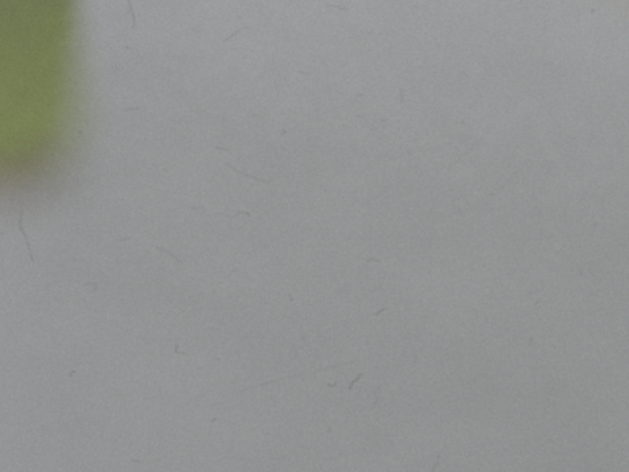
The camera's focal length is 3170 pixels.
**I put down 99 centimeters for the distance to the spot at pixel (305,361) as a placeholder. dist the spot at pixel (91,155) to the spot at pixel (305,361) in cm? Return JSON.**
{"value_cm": 13.7}

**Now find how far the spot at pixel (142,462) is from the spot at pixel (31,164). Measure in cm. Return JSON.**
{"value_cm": 16.6}

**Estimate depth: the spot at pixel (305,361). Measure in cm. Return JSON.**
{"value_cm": 105.1}

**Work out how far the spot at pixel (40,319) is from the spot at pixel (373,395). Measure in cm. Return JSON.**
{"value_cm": 11.7}

